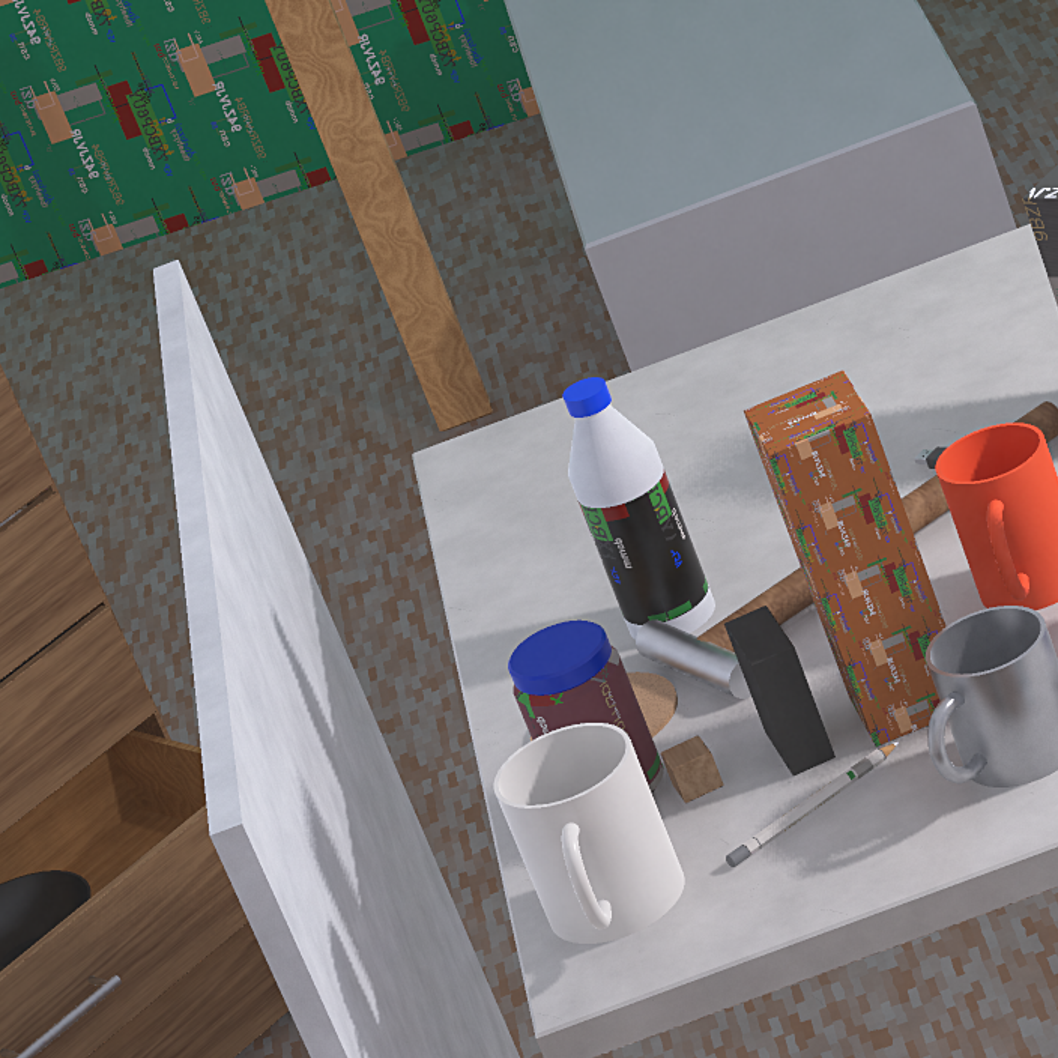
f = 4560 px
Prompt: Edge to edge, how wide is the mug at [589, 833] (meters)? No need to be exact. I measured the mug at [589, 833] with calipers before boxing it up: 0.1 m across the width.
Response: 0.1

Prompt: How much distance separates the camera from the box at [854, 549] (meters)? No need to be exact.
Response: 3.2

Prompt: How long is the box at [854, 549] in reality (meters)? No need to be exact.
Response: 0.3

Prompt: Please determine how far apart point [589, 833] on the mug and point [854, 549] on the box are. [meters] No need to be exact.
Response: 0.3

